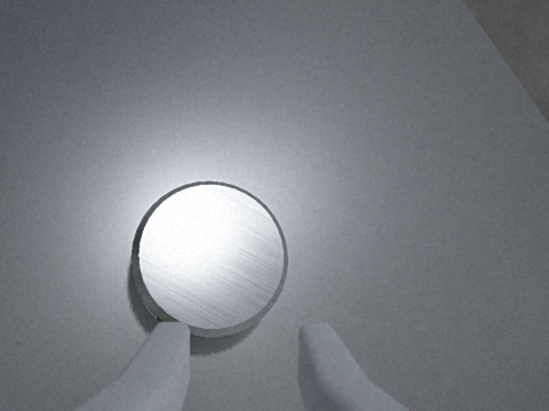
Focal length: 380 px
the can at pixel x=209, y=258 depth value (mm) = 196
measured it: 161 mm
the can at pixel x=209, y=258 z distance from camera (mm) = 161
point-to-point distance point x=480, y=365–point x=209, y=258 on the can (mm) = 167
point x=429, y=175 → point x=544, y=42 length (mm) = 276
